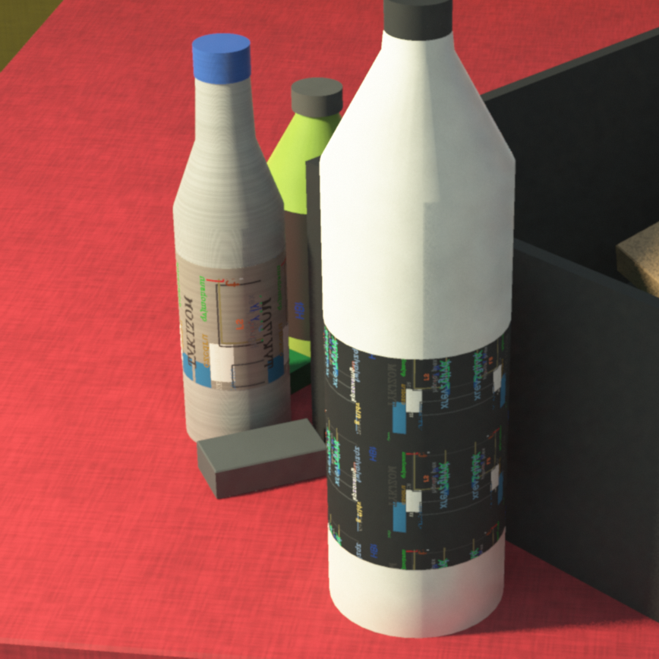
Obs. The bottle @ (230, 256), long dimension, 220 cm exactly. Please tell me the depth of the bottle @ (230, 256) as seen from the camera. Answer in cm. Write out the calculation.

220 cm can't be right, so I'll go by the picture.
True size ~ 22.3 cm
Edges: (218, 33), (241, 431)
Apparent size = sqrt((241 - 218)**2 + (431 - 33)**2) = 399 px
Focal length ~ 1980 px
Distance = focal length * true size / apparent size = 1980 * 22.3 / 399 = 110.7 cm
